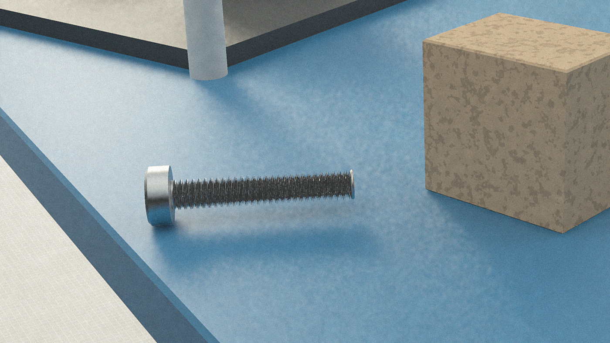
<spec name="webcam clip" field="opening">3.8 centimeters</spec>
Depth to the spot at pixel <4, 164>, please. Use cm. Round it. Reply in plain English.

Depth: 233 centimeters.

